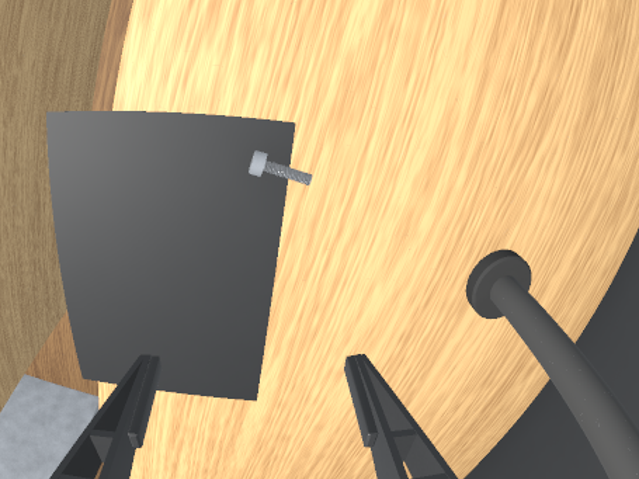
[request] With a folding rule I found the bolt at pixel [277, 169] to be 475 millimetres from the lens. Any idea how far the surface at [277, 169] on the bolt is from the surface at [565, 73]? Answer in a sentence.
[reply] A straight line from the surface at [277, 169] on the bolt to the surface at [565, 73] would be 470 millimetres long.
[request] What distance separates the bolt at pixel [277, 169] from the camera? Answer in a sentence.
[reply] The bolt at pixel [277, 169] is at a depth of 475 millimetres.
